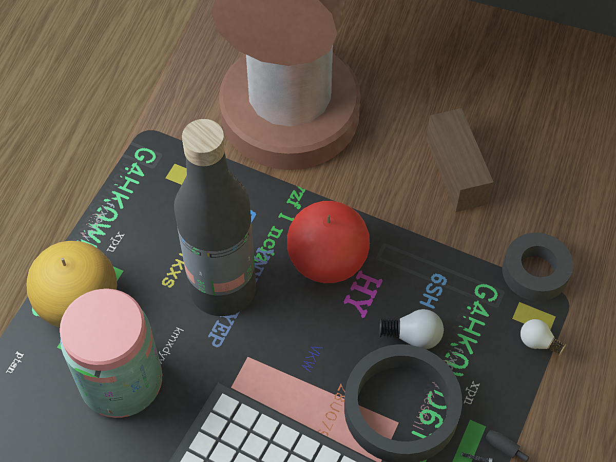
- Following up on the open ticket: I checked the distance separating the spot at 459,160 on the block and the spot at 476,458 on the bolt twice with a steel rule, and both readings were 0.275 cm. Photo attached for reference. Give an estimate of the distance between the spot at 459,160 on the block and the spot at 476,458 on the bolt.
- That 0.275 cm doesn't fit this picture. I'd estimate 0.275 meters.
